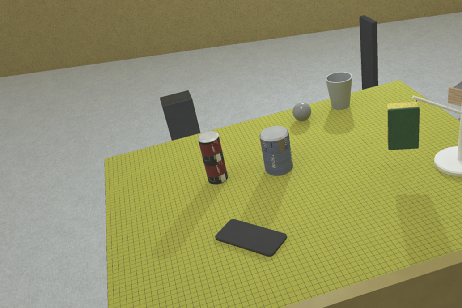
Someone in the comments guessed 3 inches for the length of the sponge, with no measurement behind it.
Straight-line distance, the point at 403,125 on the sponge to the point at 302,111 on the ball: 15.5 inches.
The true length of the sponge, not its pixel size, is 4.4 inches.
